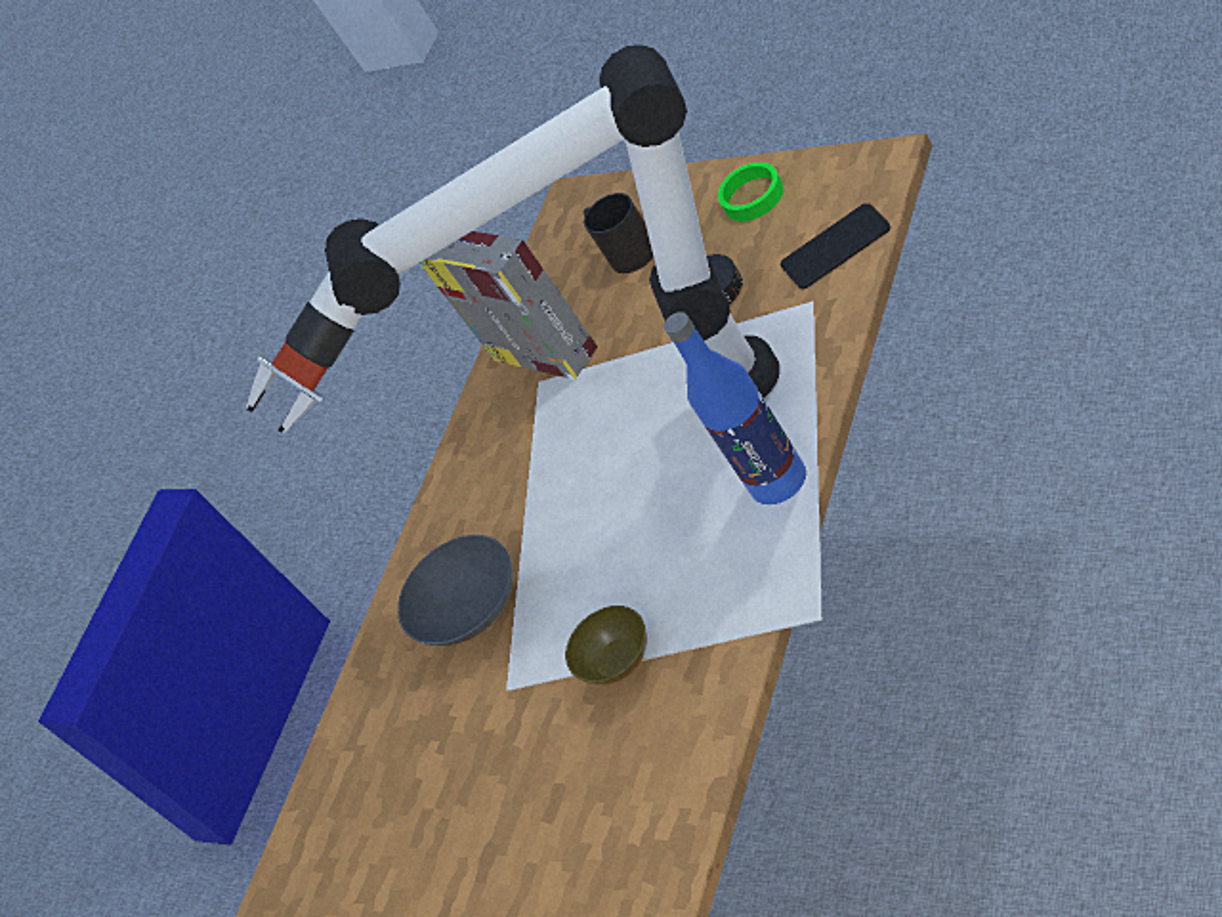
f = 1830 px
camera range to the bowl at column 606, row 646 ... 7.2 ft
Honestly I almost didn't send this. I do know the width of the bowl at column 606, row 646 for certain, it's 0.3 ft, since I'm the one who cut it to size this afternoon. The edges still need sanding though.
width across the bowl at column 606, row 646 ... 0.3 ft
